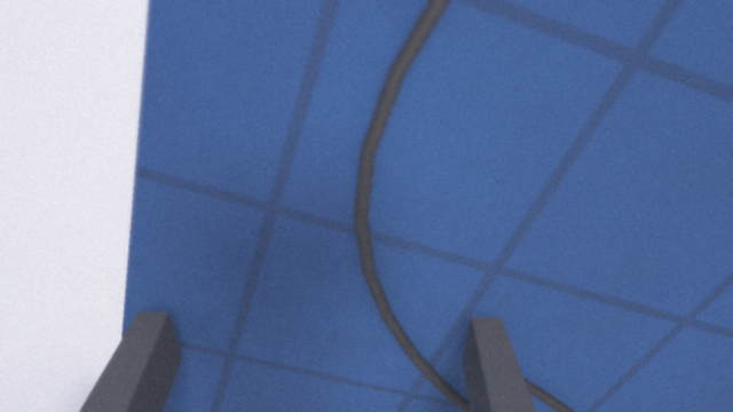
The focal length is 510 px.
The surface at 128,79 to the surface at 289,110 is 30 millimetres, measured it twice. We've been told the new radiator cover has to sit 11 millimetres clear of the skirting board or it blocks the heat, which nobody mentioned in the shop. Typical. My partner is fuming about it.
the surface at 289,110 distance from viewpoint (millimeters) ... 97
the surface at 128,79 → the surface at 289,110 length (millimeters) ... 30
